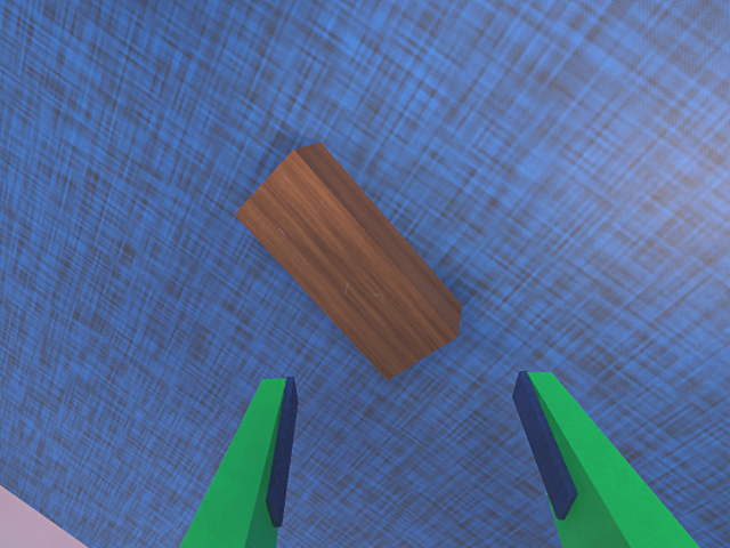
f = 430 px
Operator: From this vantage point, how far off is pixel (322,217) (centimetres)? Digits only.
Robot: 12
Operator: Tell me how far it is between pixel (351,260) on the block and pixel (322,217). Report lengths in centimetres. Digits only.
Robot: 1.5
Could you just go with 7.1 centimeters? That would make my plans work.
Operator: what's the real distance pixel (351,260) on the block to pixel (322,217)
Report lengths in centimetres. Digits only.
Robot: 1.5
